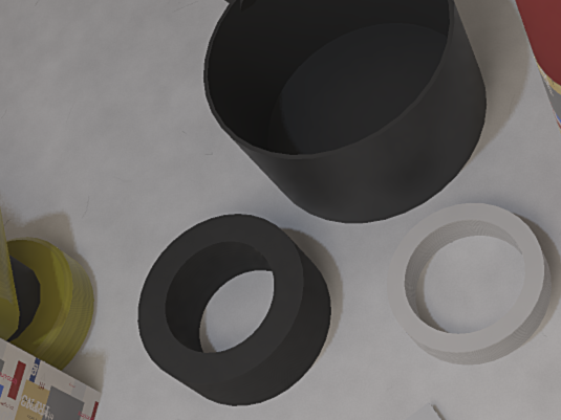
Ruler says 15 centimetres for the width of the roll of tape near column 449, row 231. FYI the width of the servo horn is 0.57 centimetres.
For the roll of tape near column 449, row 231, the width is 15 centimetres.
